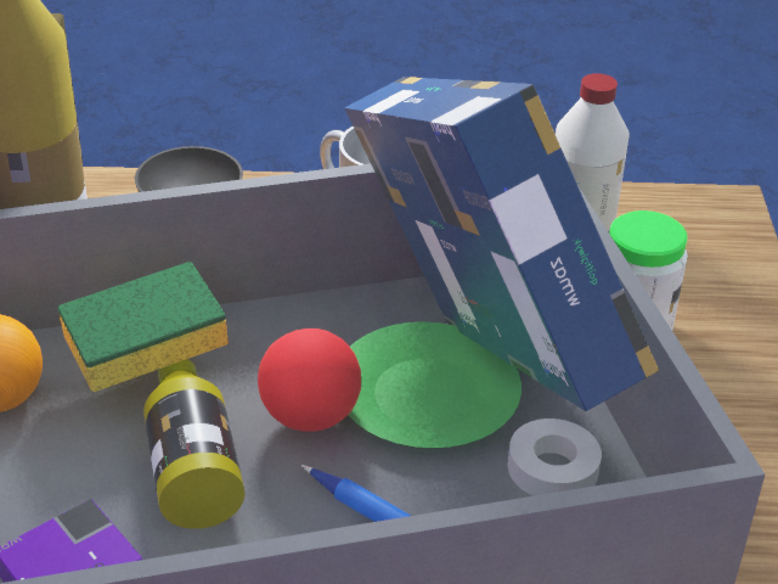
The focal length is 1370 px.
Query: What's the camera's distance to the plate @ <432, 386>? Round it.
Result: 110 centimetres
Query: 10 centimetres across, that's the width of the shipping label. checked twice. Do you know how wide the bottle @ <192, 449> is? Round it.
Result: 6 centimetres
